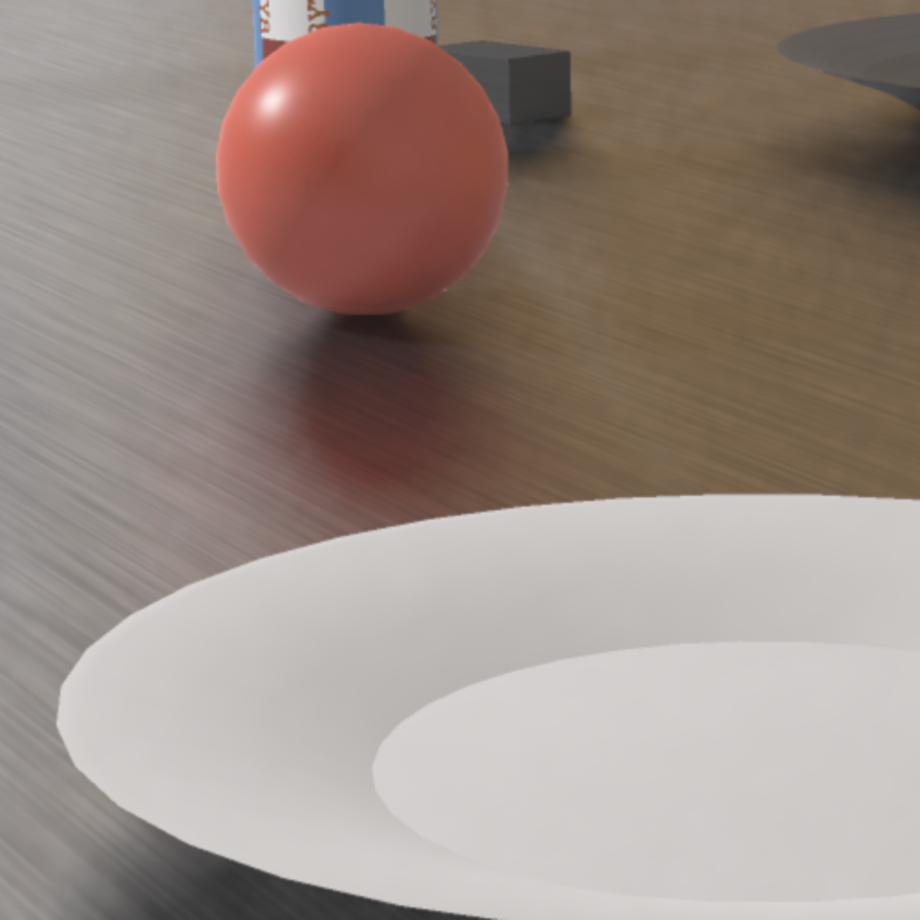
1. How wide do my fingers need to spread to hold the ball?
My estimate is 0.07 metres.
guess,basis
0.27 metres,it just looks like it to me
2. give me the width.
Around 0.07 metres, I'd say.
